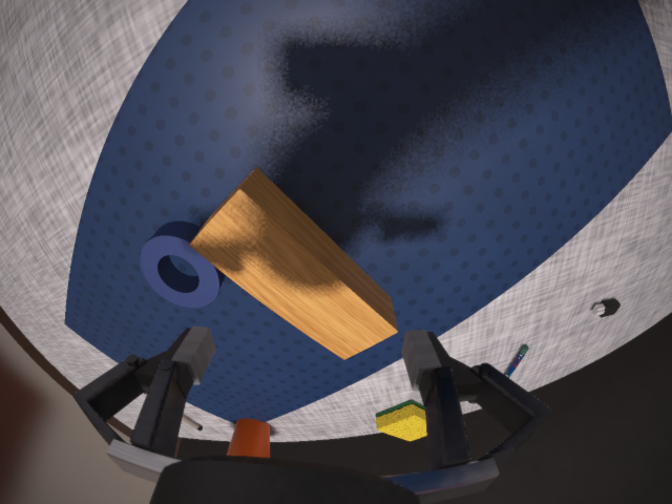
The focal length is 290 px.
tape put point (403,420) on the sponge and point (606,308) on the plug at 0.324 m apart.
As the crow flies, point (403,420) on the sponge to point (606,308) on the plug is 0.324 m.
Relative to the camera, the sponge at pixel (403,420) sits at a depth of 0.346 m.
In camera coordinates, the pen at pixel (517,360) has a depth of 0.313 m.
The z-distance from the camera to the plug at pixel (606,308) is 0.261 m.
